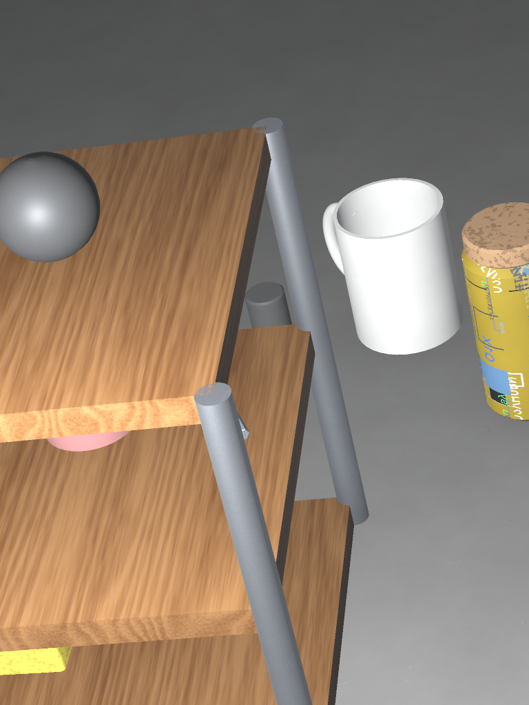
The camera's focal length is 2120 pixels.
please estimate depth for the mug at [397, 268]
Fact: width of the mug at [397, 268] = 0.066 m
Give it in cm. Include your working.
Physical size = 6.6 cm (given)
Edge pixels: (345, 275), (453, 257)
Size in the image = √((453 - 345)² + (275 - 257)²) = 109 px
Depth = focal length × physical size / size in the image = 2120 × 6.6 / 109 = 128.4 cm
